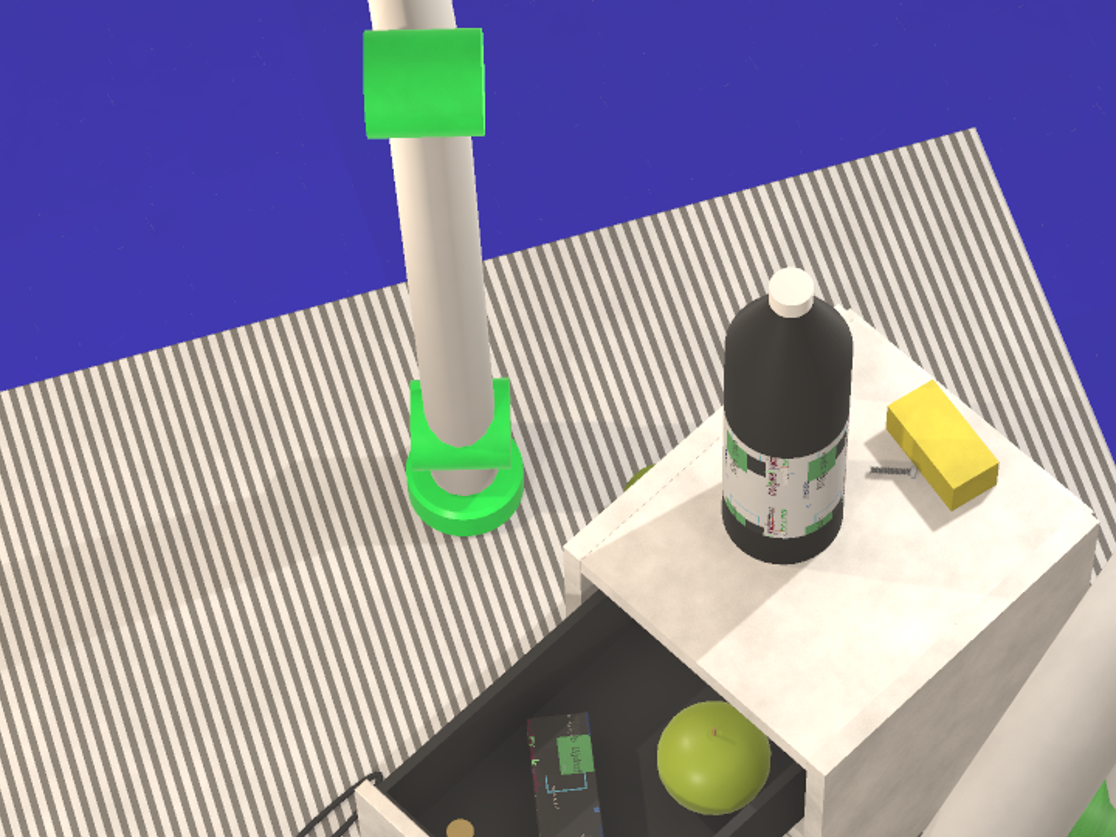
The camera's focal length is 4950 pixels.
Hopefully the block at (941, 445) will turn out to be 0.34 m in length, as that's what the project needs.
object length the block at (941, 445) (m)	0.09
